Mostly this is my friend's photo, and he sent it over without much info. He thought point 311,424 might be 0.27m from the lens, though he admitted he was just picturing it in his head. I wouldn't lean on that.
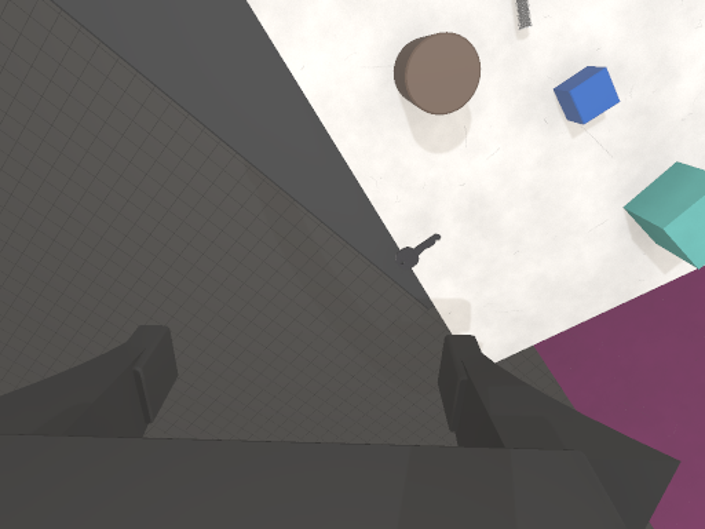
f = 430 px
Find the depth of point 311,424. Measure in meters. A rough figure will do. It's roughly 1.75m from the lens.
